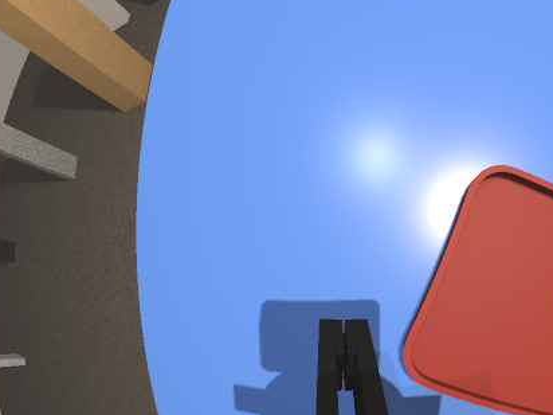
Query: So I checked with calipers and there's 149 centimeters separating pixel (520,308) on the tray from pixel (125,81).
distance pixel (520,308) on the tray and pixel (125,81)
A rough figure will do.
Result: 149 centimeters.
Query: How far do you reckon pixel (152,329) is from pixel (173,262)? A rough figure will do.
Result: 5 centimeters.
